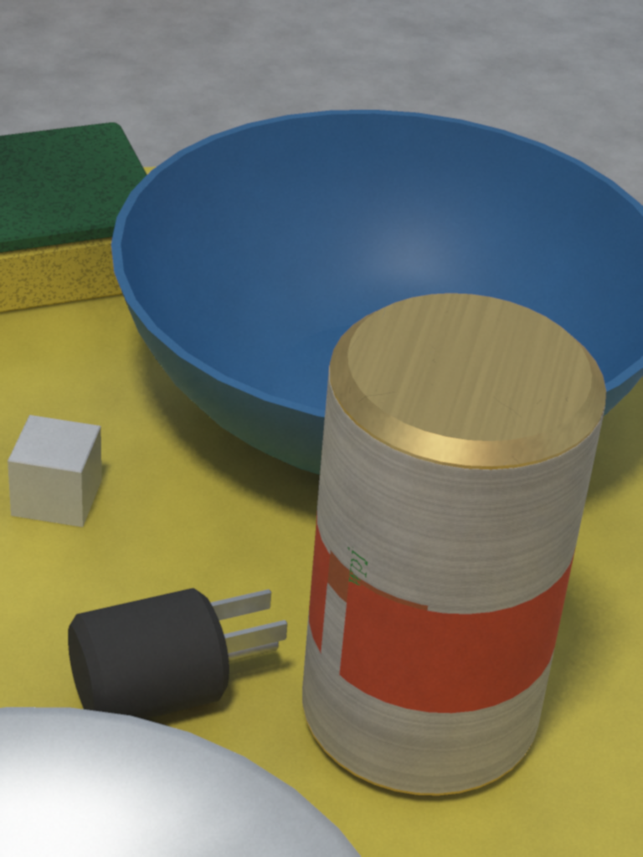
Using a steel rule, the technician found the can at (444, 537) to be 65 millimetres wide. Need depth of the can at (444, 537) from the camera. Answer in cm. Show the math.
True size = 6.5 cm (from the question)
Edge pixels: (316, 517), (570, 570)
Size in pixels = sqrt((570 - 316)^2 + (570 - 517)^2) = 259 px
Focal length: about 1780 px
Distance = focal length * true size / size in pixels = 1780 * 6.5 / 259 = 44.7 cm
